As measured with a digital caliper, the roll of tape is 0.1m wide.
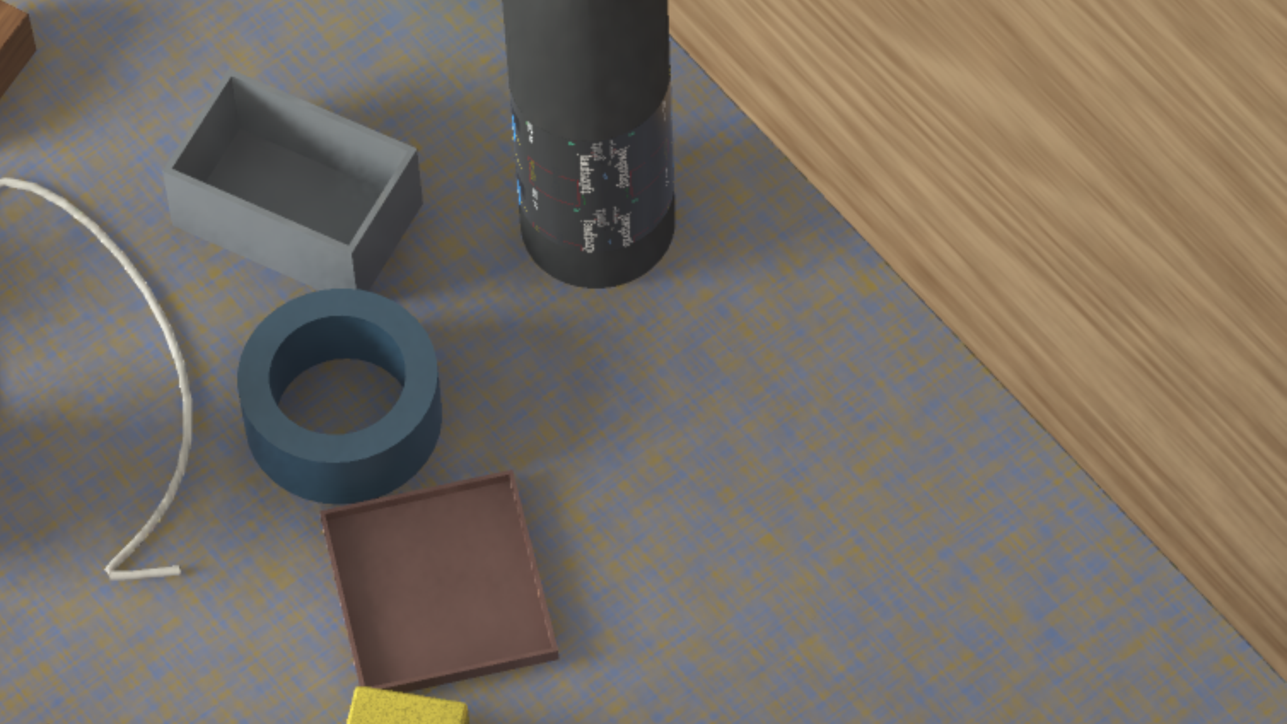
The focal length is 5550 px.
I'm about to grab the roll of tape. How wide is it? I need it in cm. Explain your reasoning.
Physical size ≈ 10.0 cm (your figure)
Answer: 10.0 cm
